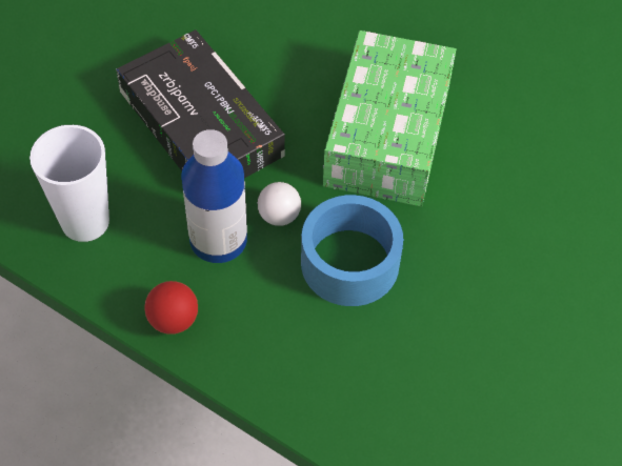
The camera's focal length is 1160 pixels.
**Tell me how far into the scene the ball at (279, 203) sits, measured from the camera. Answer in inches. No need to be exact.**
44 in.

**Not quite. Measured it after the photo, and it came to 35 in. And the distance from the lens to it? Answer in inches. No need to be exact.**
35 in.

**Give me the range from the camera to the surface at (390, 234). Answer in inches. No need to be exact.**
34 in.

